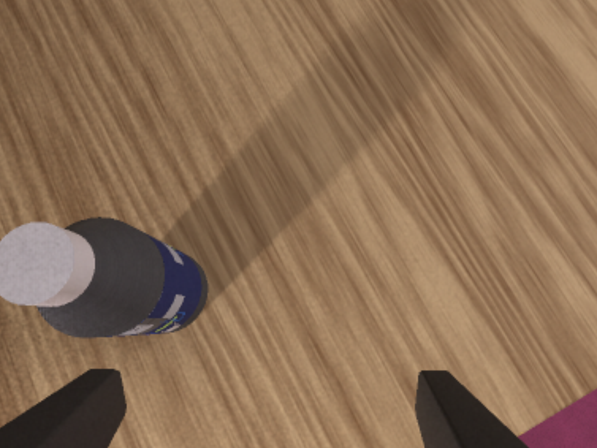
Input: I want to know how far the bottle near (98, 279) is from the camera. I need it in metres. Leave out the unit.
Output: 0.159
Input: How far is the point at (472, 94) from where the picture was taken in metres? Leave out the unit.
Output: 0.29
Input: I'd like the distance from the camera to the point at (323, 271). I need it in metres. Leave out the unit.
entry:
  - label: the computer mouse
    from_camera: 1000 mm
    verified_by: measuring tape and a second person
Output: 0.263
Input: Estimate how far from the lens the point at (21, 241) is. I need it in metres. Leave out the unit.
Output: 0.147
